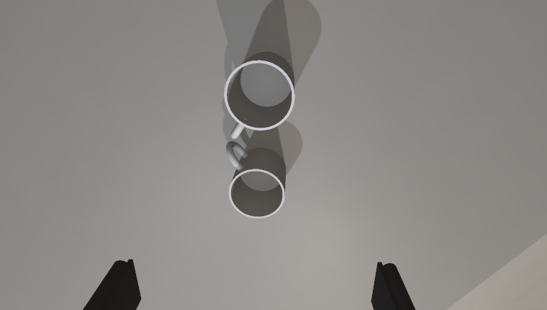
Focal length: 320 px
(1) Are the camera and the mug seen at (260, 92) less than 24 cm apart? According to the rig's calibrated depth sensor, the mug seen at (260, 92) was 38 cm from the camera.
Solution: No.
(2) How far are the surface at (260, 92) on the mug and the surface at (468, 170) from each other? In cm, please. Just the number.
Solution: 28.4
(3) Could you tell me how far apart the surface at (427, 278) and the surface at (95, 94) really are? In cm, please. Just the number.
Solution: 52.4
